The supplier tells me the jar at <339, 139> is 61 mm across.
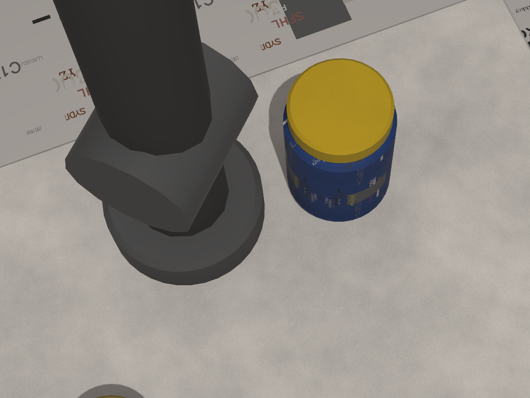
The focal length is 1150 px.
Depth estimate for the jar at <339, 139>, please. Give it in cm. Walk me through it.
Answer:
Physical span = 6.1 cm (given)
Opposite edges: (284, 140), (395, 140)
Apparent span = 395 - 284 = 111 px
Distance from the camera = focal length * physical span / apparent span = 1150 * 6.1 / 111 = 63.2 cm
